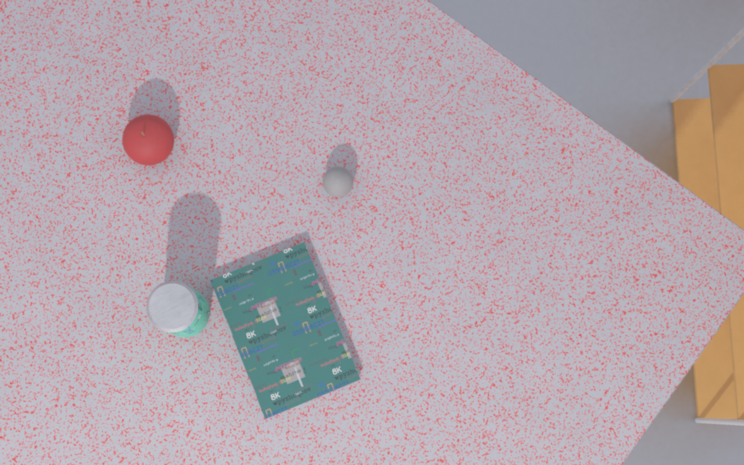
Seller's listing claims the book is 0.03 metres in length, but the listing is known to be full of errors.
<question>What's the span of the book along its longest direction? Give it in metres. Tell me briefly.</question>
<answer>Estimated 0.2 metres.</answer>
